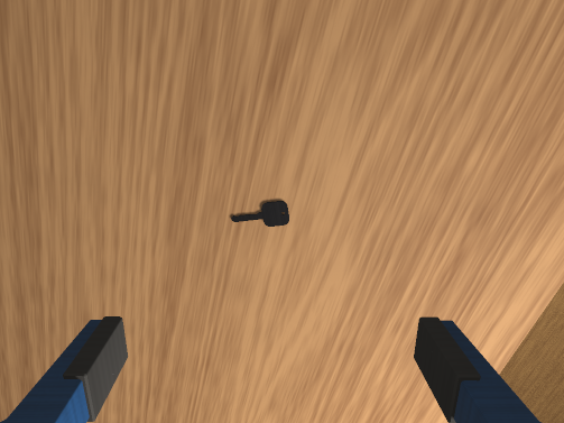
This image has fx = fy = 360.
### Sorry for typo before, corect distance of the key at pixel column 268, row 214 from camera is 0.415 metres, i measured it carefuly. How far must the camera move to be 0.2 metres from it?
It works out to 0.215 metres.

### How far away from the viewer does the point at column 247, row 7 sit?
The depth is 0.328 metres.

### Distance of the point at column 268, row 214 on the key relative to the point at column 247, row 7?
It comes to 0.211 metres.

